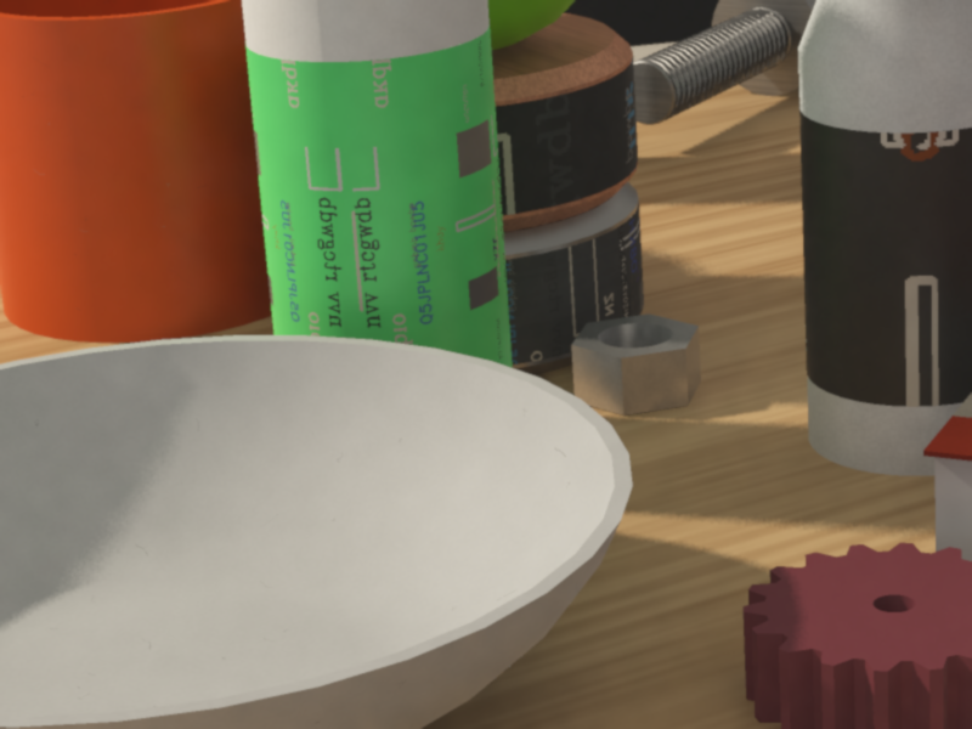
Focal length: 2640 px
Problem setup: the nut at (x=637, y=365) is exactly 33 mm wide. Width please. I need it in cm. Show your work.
Actual size ≈ 3.3 cm (from the question)
There's nothing to calculate: the width is 3.3 cm.
